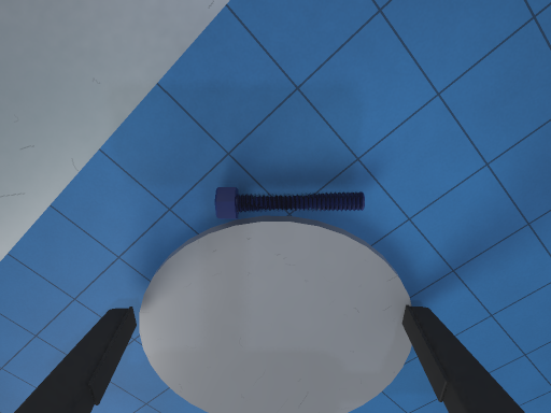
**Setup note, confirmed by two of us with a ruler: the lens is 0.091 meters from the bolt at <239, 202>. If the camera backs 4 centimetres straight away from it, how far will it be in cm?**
13.1 centimetres.

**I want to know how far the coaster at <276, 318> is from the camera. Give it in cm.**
Approx. 11.2 centimetres.

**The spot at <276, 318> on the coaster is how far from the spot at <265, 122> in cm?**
Approx. 6.3 centimetres.

